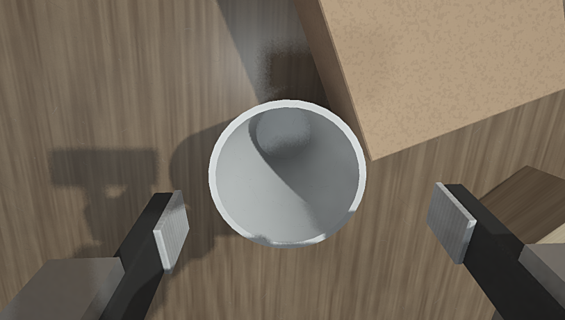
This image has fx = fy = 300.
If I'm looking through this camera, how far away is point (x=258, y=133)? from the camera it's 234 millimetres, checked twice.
234 millimetres.

